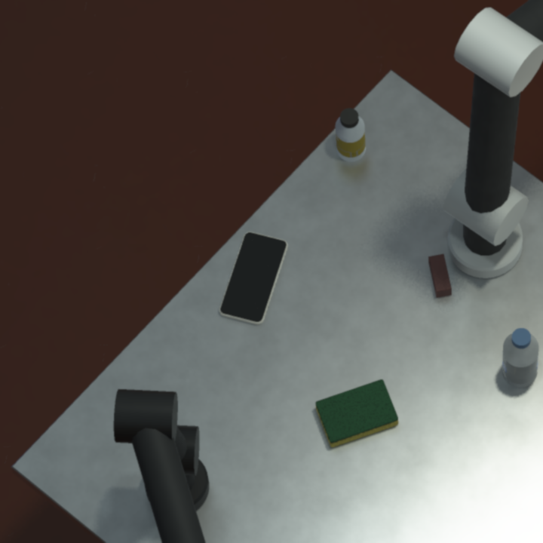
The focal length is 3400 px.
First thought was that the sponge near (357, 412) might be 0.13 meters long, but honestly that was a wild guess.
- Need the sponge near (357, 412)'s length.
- 0.12 meters
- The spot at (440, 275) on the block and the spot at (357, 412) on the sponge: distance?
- 0.27 meters
